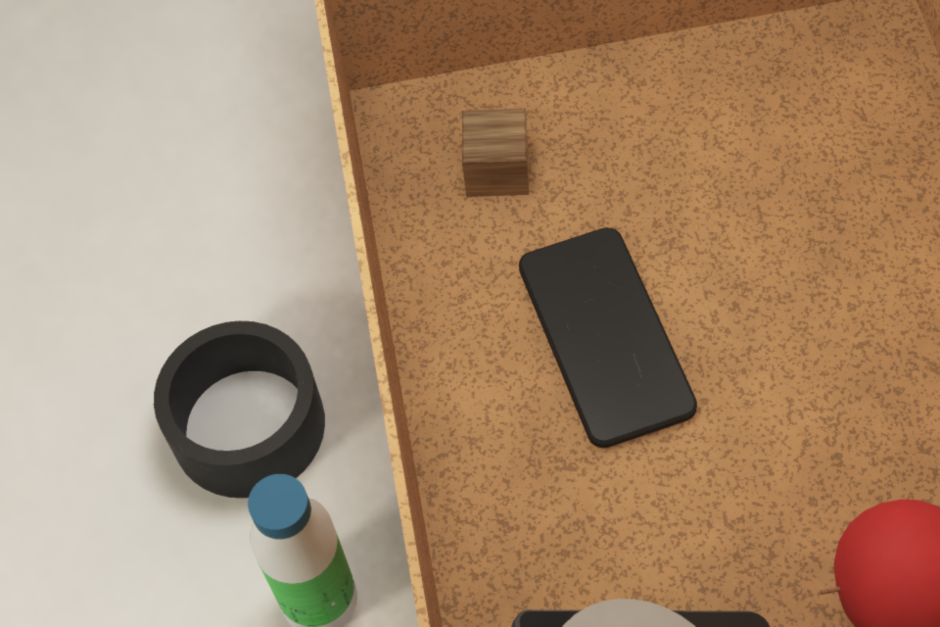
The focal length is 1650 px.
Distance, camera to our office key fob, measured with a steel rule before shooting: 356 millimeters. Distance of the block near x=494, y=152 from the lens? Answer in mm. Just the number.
1040
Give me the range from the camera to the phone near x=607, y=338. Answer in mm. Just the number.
1006
